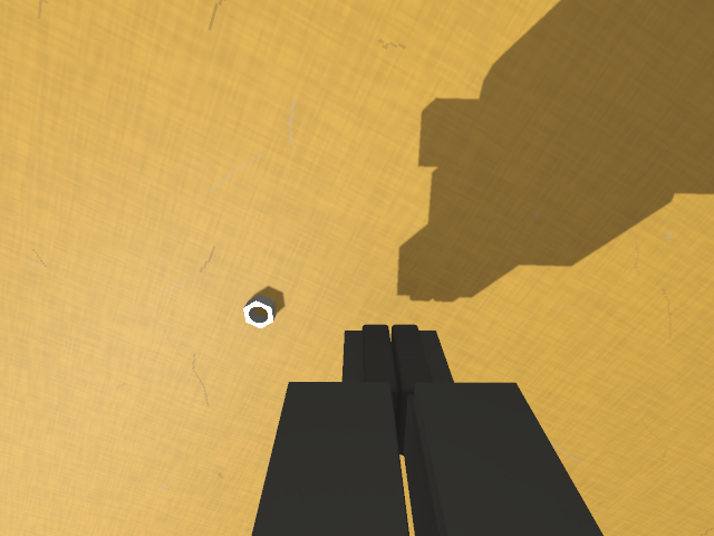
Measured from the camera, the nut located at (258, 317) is 13.3 cm away.
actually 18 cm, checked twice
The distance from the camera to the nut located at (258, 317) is 18 cm.
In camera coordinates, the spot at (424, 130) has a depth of 14.6 cm.
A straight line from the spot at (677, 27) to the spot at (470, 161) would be 8 cm long.
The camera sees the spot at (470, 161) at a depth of 15 cm.
